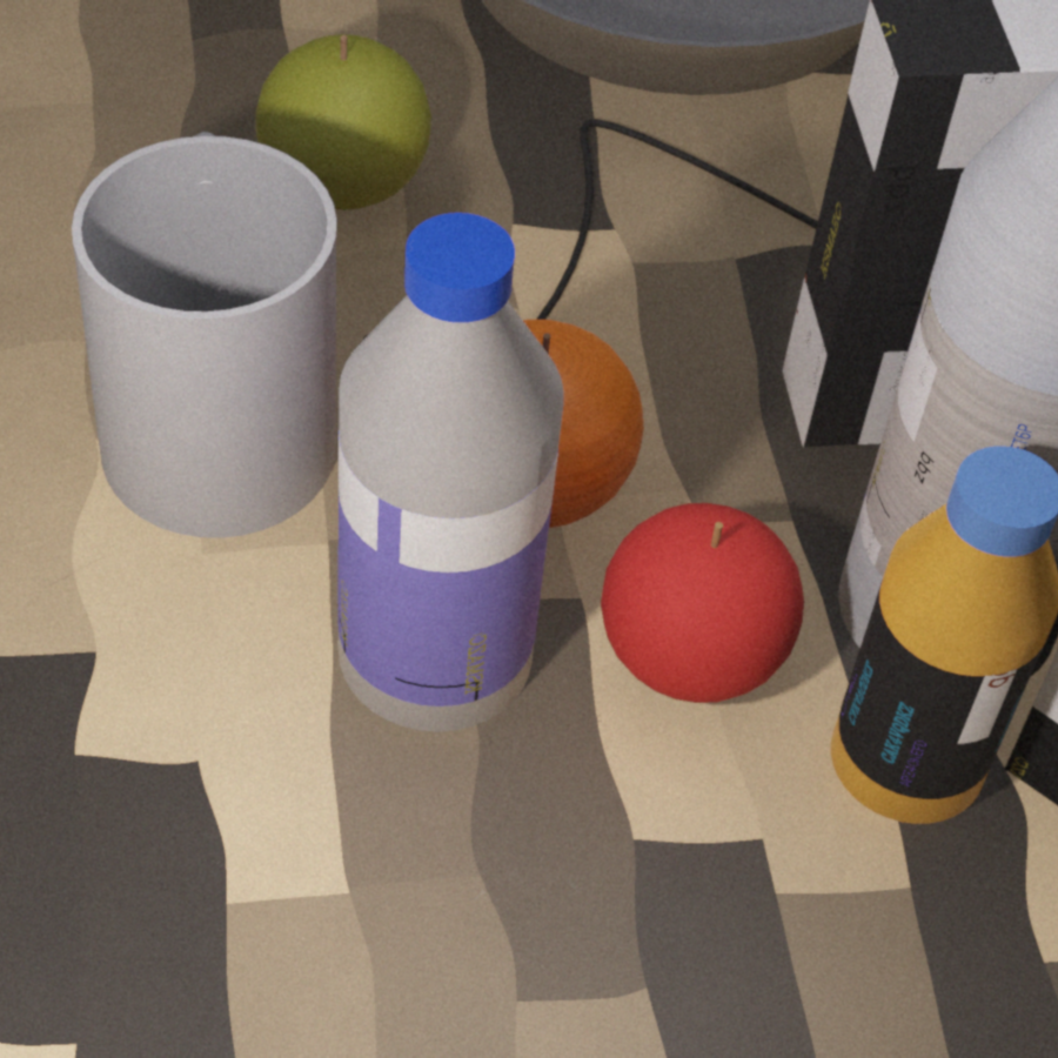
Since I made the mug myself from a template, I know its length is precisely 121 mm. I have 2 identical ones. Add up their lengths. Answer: It works out to 242 mm.
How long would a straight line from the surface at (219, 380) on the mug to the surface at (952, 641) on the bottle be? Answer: Taking depth into account, the surface at (219, 380) on the mug and the surface at (952, 641) on the bottle are 215 mm apart.
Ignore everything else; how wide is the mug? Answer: Measured across, the mug comes to 73 mm.
